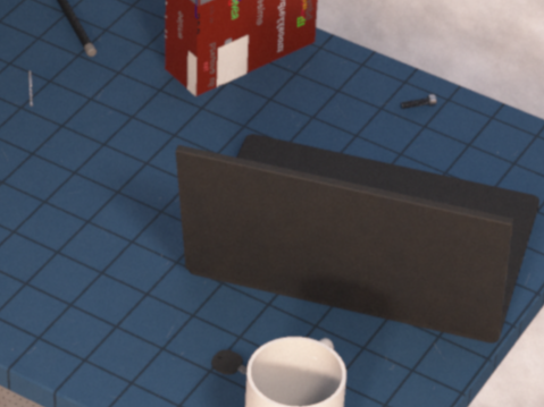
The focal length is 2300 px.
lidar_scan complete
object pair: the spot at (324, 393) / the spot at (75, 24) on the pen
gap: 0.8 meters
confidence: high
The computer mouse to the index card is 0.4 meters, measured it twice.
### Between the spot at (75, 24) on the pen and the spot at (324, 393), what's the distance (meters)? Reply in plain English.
Going straight from the spot at (75, 24) on the pen to the spot at (324, 393) covers 0.8 meters.

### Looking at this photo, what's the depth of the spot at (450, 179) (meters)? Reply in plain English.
Measured from the camera, the spot at (450, 179) is 2.9 meters away.

